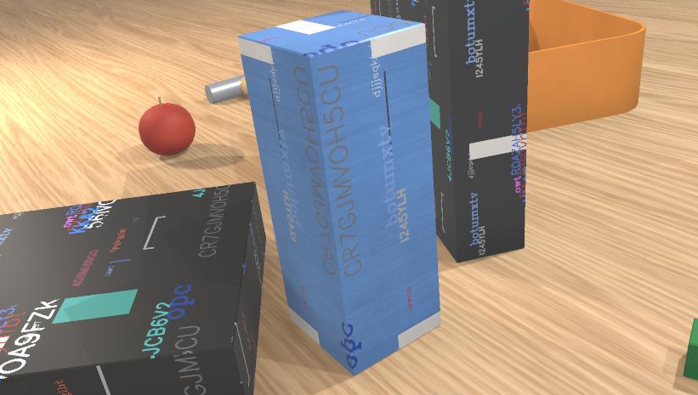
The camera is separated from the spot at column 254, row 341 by 40.5 centimeters.
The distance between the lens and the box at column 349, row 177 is 32.9 centimeters.
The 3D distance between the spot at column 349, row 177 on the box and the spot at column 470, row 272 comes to 17.4 centimeters.
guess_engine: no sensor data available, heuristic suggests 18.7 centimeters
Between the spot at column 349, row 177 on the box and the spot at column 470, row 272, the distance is 17.4 centimeters.
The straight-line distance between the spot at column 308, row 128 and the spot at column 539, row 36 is 69.2 centimeters.
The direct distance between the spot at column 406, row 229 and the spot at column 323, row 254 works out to 5.1 centimeters.
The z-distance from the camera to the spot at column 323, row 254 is 35.5 centimeters.
